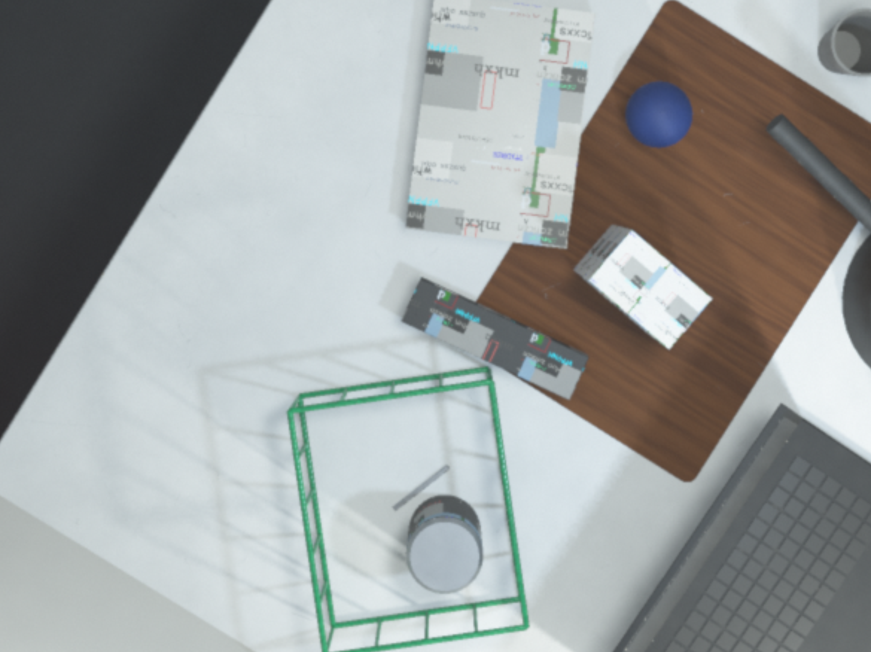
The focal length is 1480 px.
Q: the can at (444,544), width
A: 0.07 m
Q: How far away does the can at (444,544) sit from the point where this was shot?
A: 1.41 m
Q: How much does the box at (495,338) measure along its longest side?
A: 0.18 m
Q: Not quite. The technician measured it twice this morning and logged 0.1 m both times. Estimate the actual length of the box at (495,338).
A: 0.1 m
